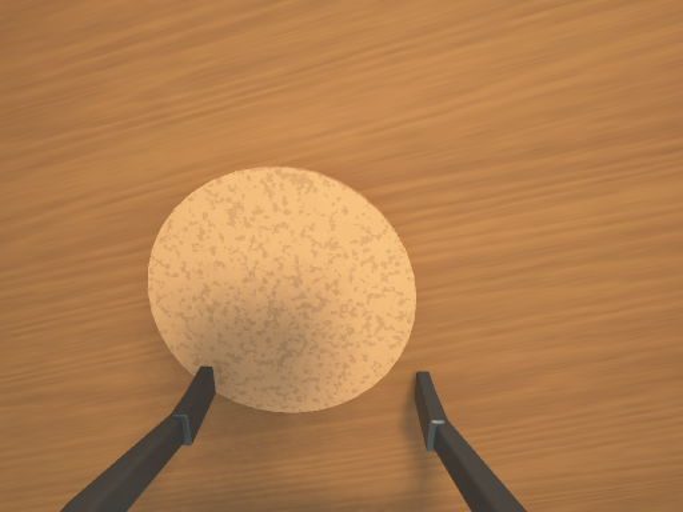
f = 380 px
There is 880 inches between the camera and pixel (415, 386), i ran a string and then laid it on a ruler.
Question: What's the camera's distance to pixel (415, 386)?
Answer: It looks closer to 6 inches, so I'd double-check that 880 inches.

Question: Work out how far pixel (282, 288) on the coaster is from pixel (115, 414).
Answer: roughly 4 inches

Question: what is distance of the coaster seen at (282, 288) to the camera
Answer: roughly 5.5 inches

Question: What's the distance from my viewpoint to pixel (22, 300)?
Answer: roughly 5.9 inches

